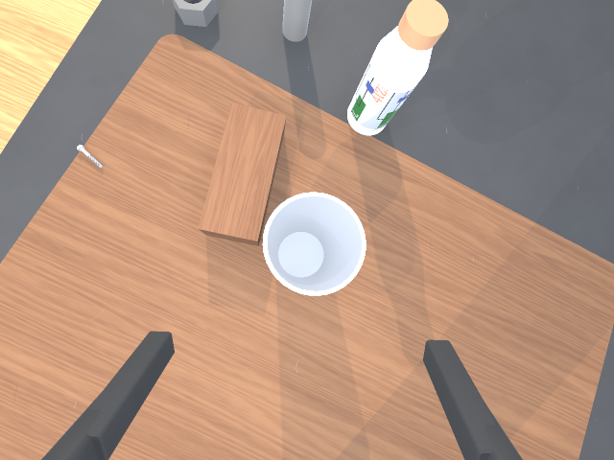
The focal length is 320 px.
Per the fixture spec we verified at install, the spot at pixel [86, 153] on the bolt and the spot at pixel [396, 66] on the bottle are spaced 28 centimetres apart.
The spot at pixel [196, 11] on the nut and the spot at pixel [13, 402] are 38.3 centimetres apart.
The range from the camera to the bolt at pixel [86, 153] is 29.2 centimetres.
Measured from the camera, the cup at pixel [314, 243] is 30.5 centimetres away.
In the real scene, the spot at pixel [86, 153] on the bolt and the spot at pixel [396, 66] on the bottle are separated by 28 centimetres, point to point.
